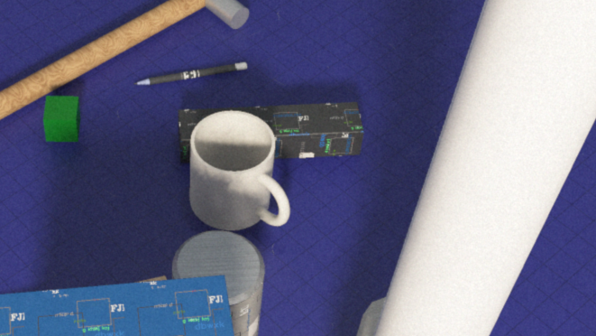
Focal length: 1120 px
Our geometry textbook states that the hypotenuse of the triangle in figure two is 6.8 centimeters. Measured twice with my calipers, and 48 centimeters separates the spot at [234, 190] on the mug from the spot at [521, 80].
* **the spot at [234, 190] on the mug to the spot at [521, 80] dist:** 48 centimeters
